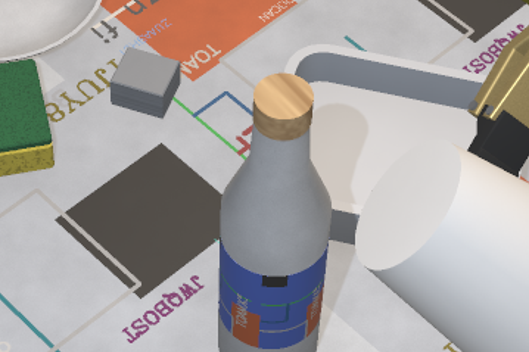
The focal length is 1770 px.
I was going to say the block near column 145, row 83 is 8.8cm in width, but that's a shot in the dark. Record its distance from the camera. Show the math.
Actual span ≈ 4.1 cm
Endpoints: (115, 73), (175, 91)
Span in the image = √((175 − 115)² + (91 − 73)²) = 63 px
Depth = focal length × actual span / span in the image = 1770 × 4.1 / 63 = 115.2 cm
